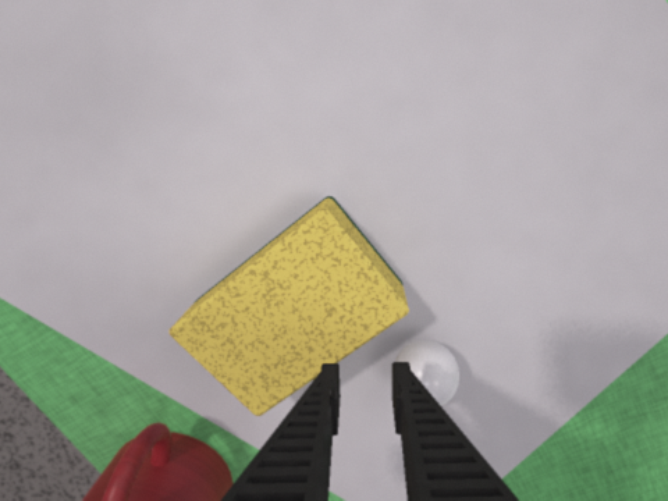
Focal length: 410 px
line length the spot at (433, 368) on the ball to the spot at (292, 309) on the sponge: 75 mm
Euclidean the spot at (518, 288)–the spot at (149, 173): 198 mm
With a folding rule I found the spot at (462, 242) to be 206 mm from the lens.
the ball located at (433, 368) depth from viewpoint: 196 mm
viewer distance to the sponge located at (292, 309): 186 mm
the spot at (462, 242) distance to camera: 206 mm
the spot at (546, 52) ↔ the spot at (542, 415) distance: 201 mm
